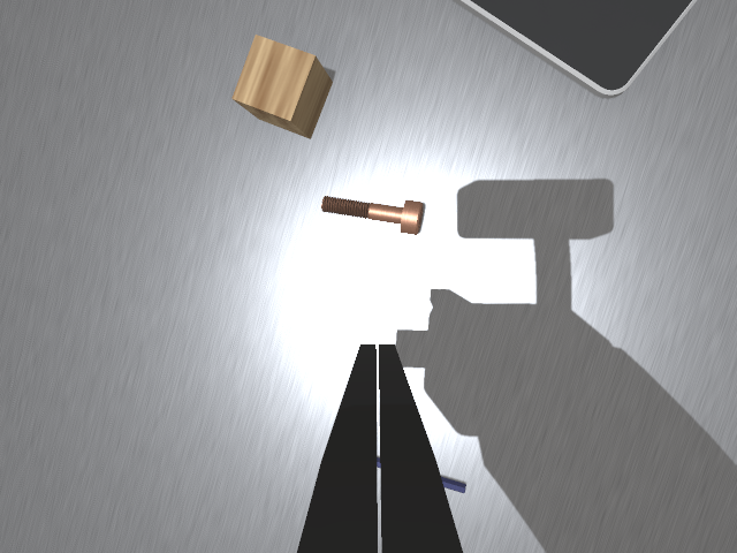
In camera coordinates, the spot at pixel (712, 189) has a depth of 25.1 centimetres.
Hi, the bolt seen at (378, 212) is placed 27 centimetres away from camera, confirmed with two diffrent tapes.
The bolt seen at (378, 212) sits 27 centimetres from the camera.
